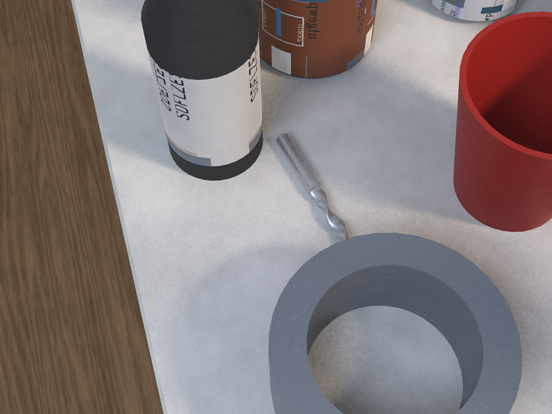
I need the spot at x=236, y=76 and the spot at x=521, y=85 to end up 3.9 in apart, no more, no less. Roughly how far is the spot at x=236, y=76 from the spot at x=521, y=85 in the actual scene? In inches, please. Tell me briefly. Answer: ~6 in
